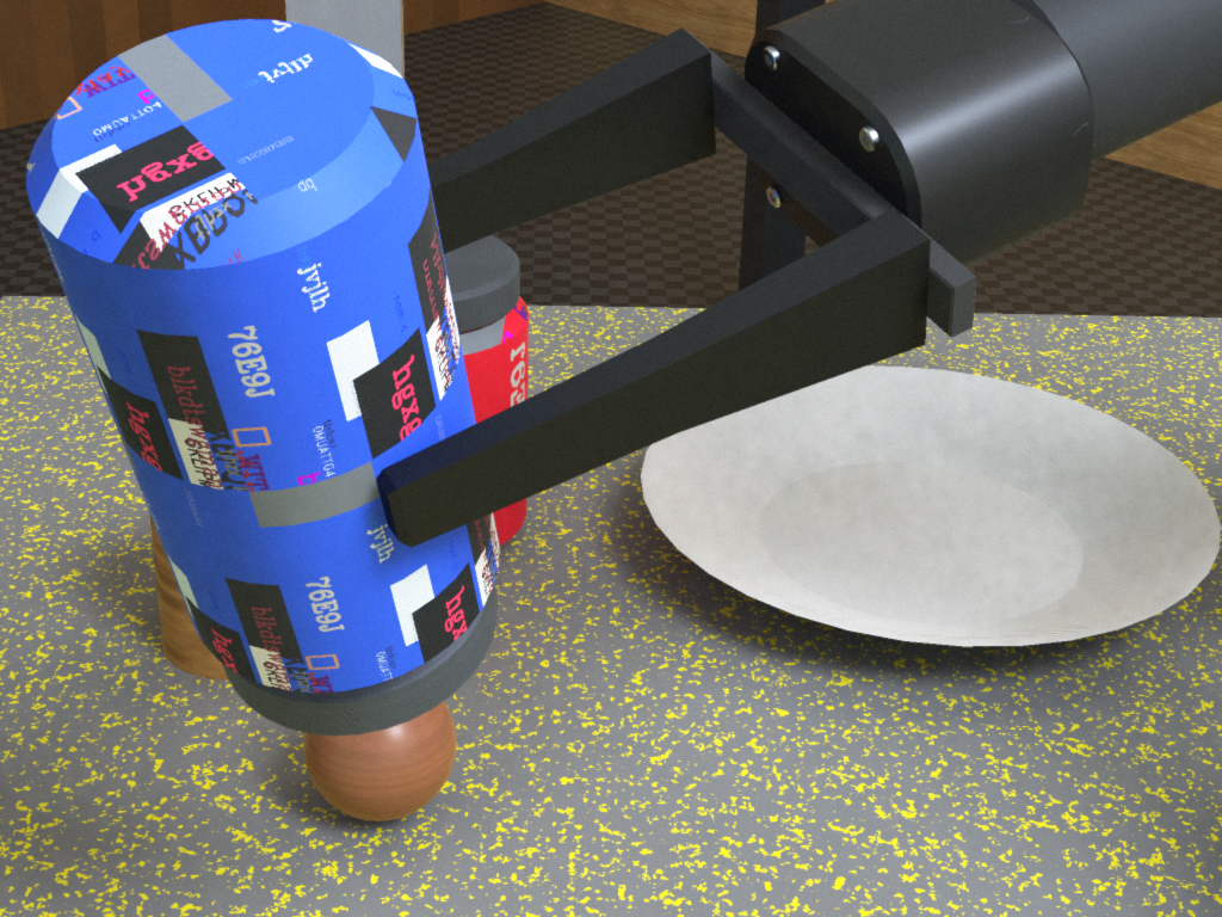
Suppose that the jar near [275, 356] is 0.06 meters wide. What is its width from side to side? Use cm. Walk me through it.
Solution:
Real span ≈ 6.0 cm (from the question)
There's nothing to calculate: the width is 6.0 cm.
